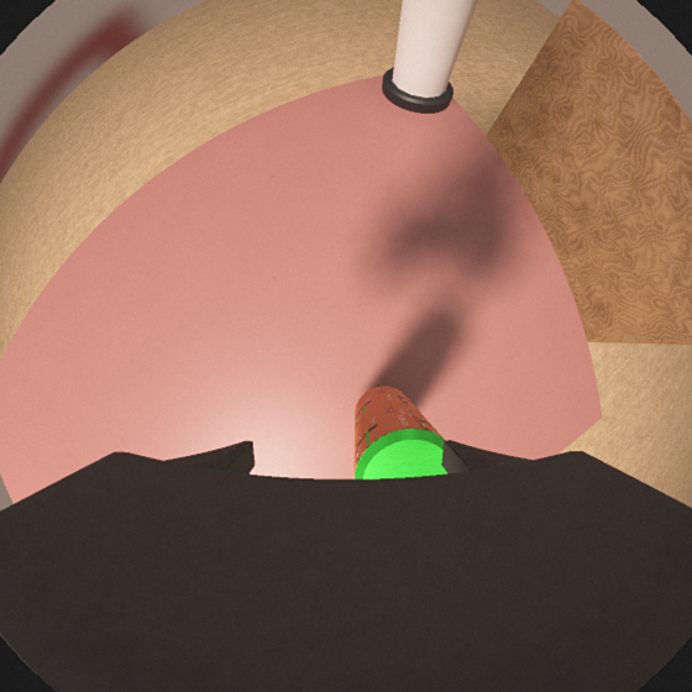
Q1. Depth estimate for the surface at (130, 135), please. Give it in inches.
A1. Roughly 45.5 inches.

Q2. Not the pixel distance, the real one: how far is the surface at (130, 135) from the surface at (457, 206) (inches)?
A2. The distance is about 90.6 inches.

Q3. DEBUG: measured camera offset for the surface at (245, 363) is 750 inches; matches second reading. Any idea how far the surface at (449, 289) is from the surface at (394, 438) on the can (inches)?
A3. It's about 7 inches.

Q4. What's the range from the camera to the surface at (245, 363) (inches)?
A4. That 750 inches doesn't fit this picture. I'd estimate 10.2 inches.

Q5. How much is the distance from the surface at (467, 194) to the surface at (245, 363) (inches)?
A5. Somewhere around 11.4 inches.

